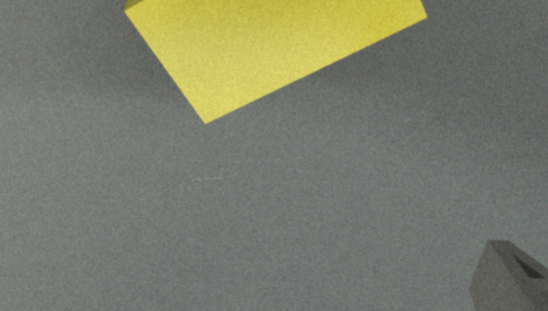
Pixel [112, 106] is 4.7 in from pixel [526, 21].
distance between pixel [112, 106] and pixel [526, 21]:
4.7 in
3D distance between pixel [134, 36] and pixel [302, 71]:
1.9 in
